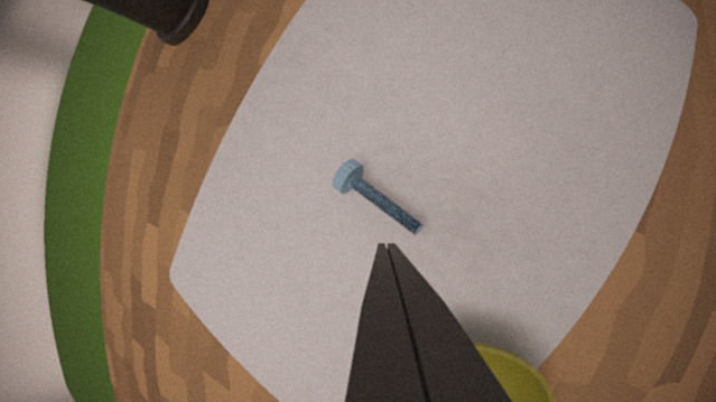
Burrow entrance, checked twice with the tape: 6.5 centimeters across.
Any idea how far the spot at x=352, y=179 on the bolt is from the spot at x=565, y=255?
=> 15.2 centimeters
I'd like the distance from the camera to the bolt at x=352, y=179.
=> 20.2 centimeters
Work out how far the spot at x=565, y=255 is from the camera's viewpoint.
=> 16.5 centimeters
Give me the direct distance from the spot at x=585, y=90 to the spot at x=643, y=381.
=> 22.9 centimeters
